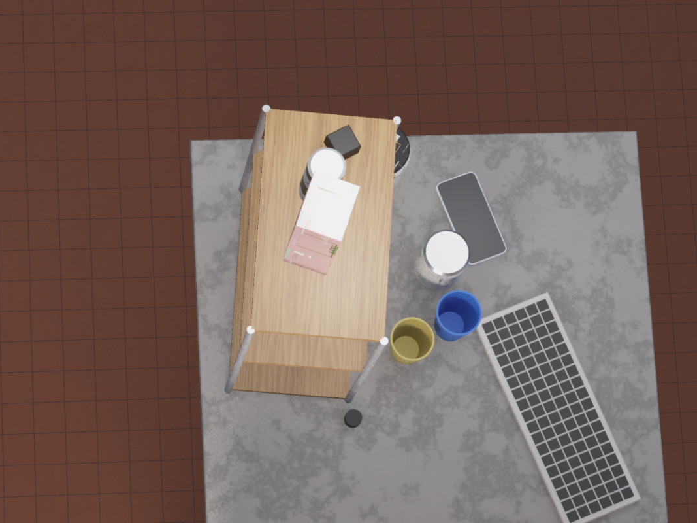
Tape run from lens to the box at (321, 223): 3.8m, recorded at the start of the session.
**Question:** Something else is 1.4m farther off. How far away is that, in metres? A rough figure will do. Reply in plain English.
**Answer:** That would be 5.2m.

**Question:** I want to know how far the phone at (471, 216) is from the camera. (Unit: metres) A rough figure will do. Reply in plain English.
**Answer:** The camera is 4.5m from the phone at (471, 216).

